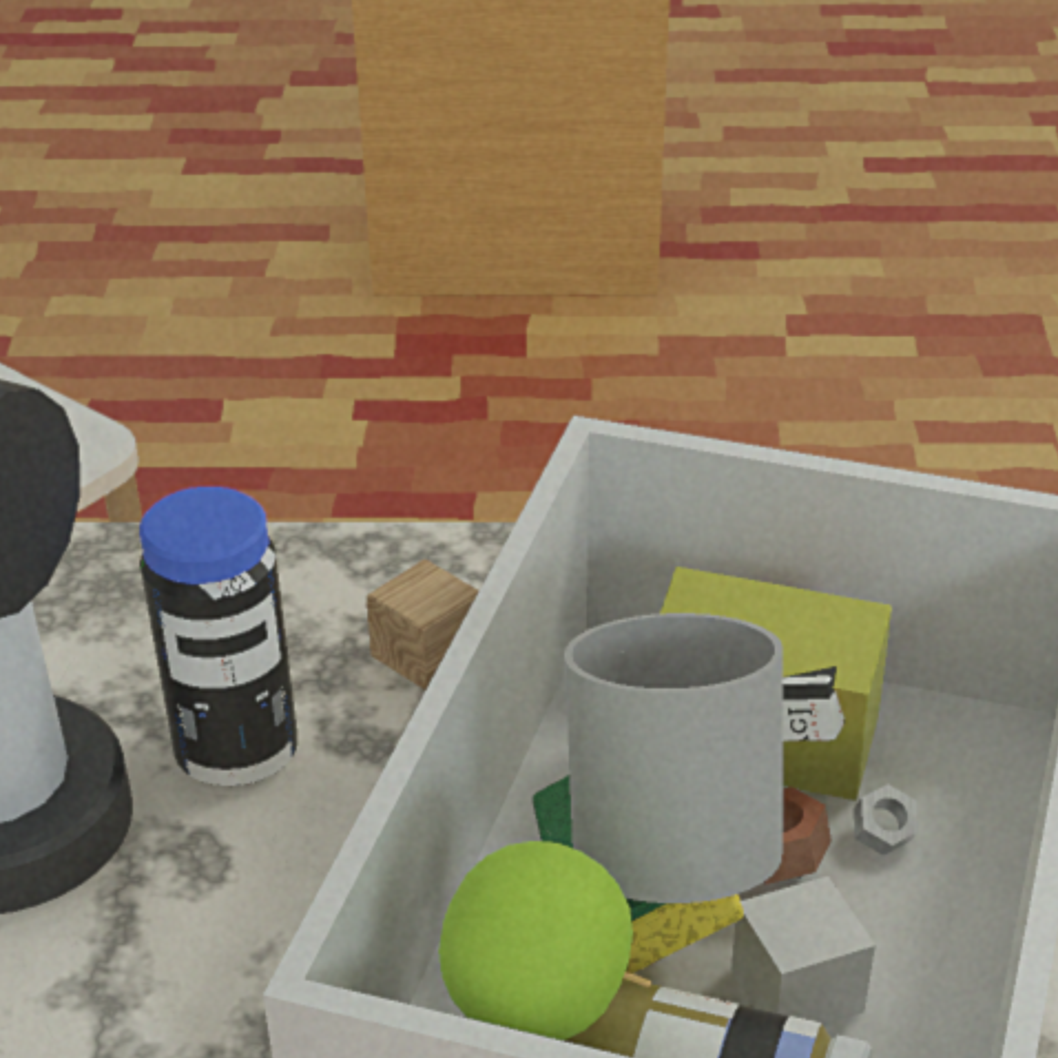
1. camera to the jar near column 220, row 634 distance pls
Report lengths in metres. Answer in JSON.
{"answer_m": 0.875}
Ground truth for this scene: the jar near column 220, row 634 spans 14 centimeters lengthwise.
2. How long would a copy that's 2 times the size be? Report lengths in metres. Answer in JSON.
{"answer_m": 0.28}
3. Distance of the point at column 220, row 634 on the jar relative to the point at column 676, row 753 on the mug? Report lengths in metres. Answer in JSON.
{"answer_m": 0.244}
